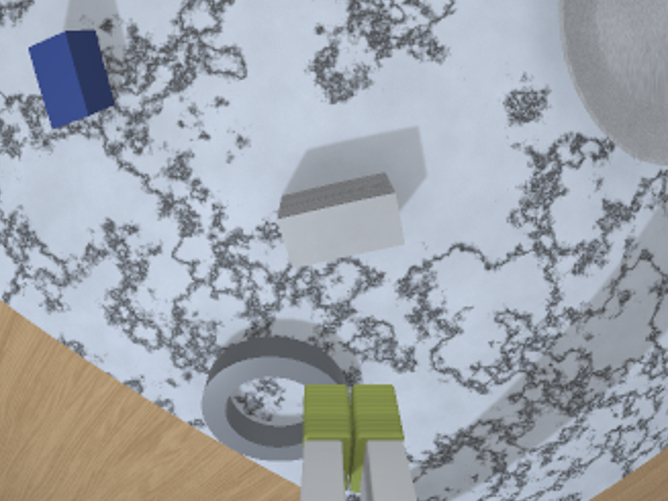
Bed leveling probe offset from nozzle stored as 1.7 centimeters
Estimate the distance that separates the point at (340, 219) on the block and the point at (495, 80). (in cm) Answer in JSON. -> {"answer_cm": 12.7}
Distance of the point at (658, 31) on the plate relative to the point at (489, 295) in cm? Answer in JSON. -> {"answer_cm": 22.4}
